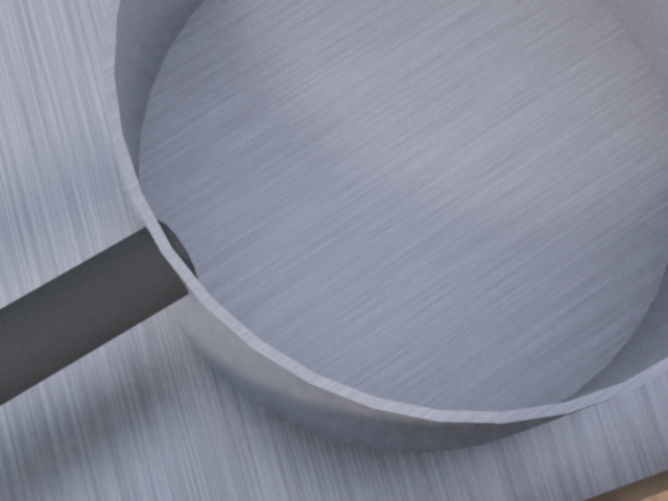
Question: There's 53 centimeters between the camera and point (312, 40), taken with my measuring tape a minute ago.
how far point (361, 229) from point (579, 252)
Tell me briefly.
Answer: A string stretched from point (361, 229) to point (579, 252) would measure 7 centimeters.

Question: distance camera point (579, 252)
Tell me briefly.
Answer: The distance from the camera to point (579, 252) is 52 centimeters.

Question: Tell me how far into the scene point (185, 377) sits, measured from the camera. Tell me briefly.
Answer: Relative to the camera, point (185, 377) sits at a depth of 50 centimeters.

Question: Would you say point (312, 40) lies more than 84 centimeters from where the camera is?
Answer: no

